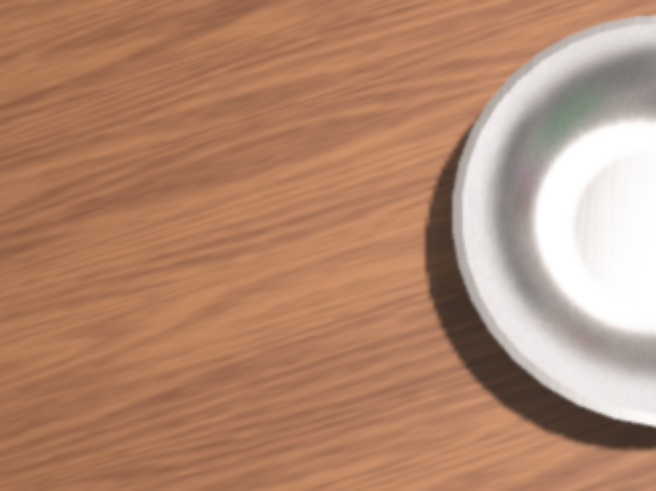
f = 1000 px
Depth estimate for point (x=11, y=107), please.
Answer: 382 millimetres
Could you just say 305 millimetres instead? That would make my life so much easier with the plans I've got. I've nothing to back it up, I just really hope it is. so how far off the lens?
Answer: 382 millimetres
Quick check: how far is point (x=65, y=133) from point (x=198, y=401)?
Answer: 112 millimetres
